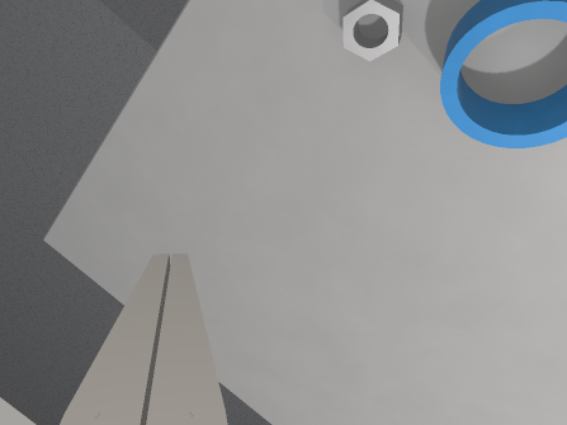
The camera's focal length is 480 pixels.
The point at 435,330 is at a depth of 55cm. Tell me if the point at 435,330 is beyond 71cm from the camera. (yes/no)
no
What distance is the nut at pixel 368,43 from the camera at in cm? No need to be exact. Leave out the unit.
38
